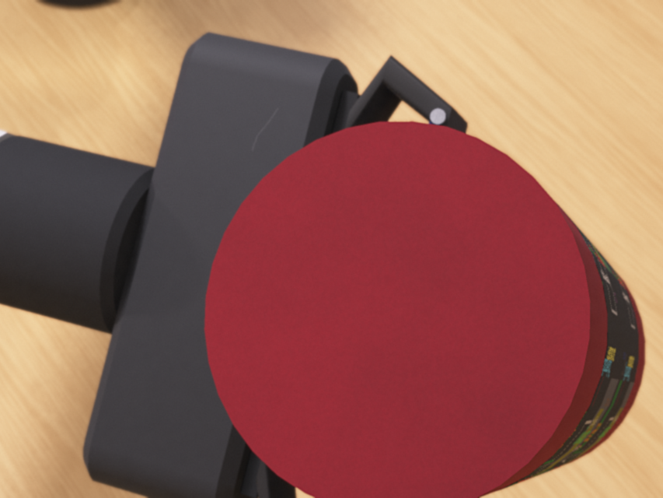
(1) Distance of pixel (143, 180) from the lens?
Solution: ~0.447 metres
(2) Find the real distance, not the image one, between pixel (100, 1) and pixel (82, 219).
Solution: ~0.505 metres
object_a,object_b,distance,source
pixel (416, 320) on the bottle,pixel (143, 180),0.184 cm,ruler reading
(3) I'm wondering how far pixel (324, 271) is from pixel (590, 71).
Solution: ~0.622 metres
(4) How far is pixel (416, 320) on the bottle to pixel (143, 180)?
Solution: I think there's been a mix-up: it looks like 0.184 metres, not 0.184 cm.
